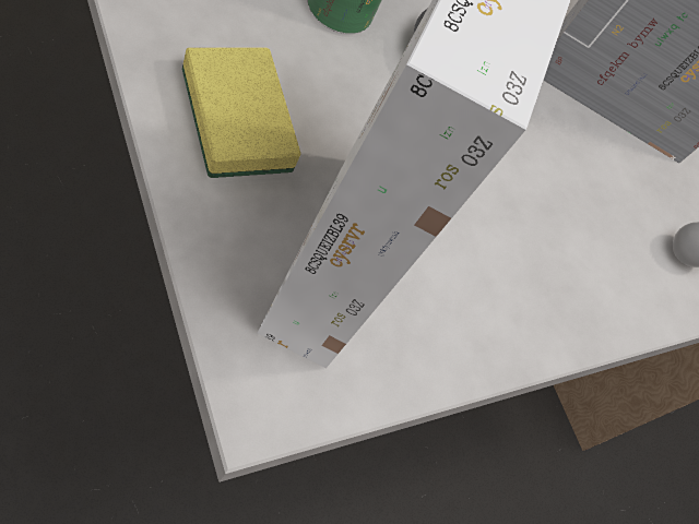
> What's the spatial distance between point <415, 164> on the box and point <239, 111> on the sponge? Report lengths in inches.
Estimated: 11.6 in.
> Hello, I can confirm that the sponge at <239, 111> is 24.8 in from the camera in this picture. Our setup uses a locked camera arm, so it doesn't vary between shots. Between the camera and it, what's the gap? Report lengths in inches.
The camera is 24.8 in from the sponge at <239, 111>.
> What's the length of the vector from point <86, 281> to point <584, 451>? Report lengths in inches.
43.7 in
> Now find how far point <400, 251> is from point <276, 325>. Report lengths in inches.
I get 6.1 in.
